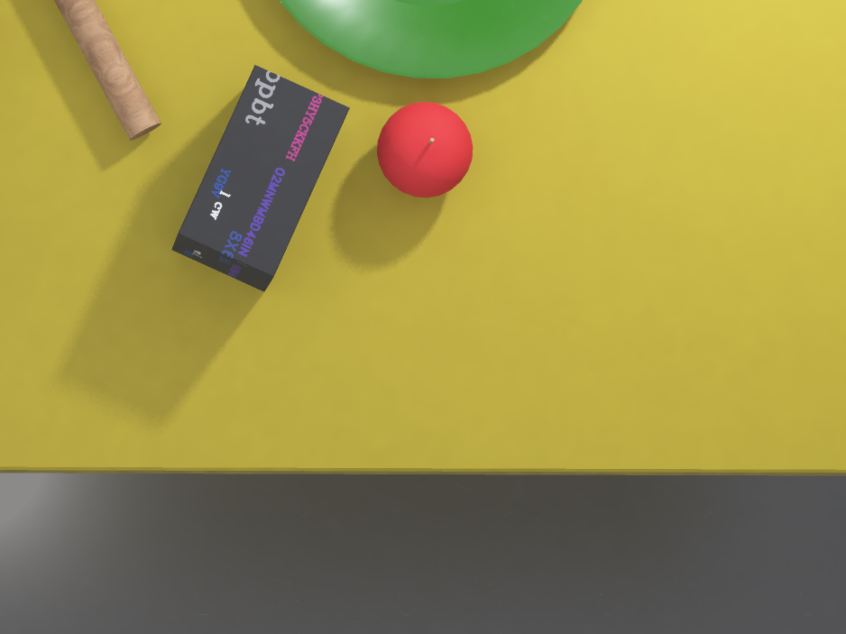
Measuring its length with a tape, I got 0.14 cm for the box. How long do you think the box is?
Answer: I think there's been a mix-up: it looks like 0.14 m, not 0.14 cm.
